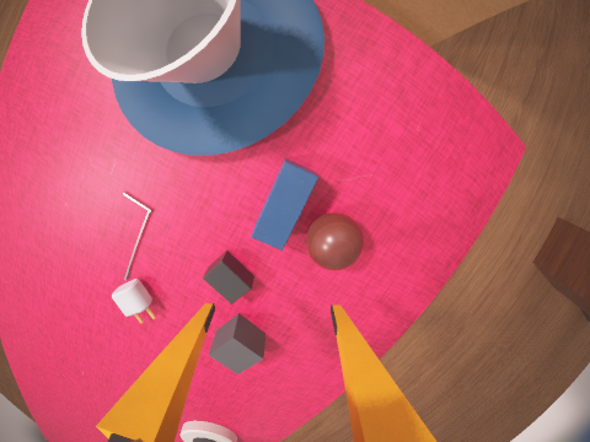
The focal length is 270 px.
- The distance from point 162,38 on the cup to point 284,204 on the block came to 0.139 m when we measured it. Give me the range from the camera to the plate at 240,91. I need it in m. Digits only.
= 0.159
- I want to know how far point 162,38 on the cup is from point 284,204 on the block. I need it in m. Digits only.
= 0.139
